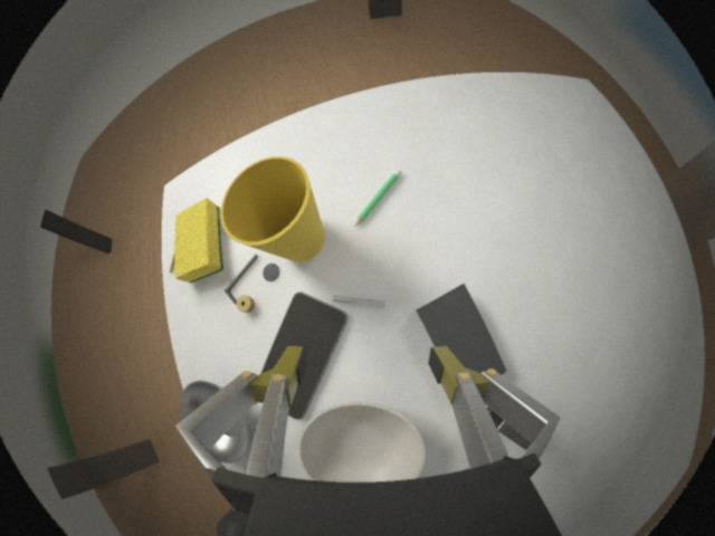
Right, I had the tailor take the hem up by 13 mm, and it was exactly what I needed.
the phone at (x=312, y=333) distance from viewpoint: 272 mm.
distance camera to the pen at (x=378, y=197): 300 mm.
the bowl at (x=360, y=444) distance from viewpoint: 239 mm.
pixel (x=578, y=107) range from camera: 317 mm.
